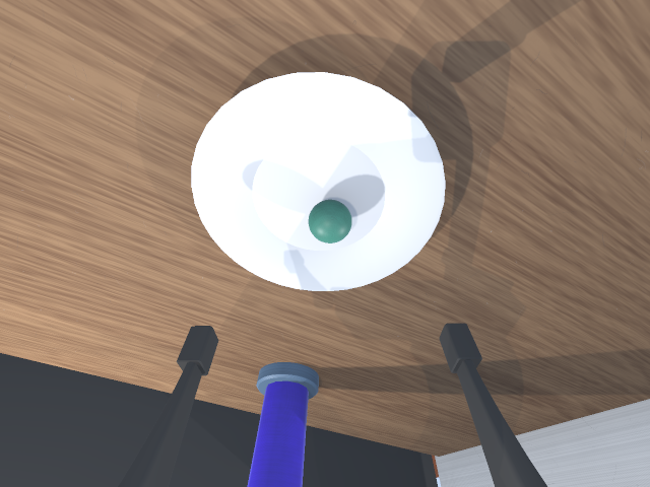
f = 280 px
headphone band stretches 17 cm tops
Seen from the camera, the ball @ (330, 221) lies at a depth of 19.2 cm.
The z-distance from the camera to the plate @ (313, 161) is 19.5 cm.
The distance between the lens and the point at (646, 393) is 41.3 cm.
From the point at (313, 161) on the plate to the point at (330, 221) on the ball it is 4.3 cm.
